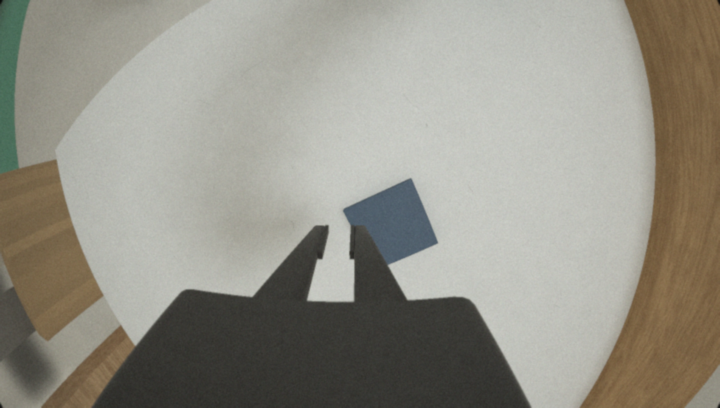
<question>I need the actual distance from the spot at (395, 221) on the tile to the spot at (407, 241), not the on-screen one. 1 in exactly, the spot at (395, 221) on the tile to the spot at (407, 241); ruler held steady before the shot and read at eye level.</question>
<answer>1 in</answer>
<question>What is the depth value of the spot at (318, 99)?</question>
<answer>9 in</answer>
